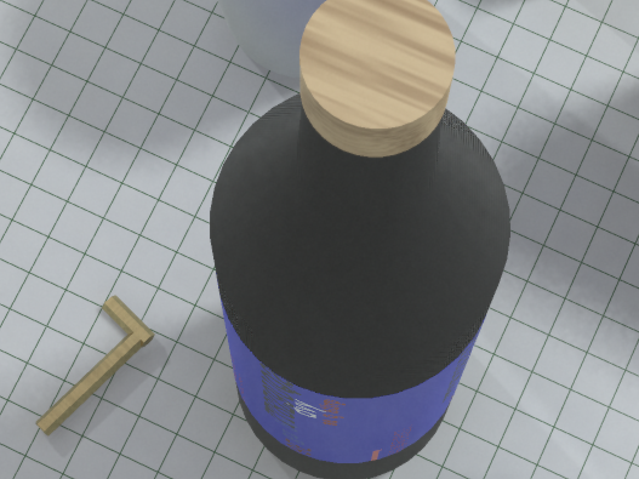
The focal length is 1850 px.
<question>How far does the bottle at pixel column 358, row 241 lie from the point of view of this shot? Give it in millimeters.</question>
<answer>416 millimeters</answer>
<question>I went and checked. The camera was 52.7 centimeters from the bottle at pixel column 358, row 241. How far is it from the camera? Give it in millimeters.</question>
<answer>527 millimeters</answer>
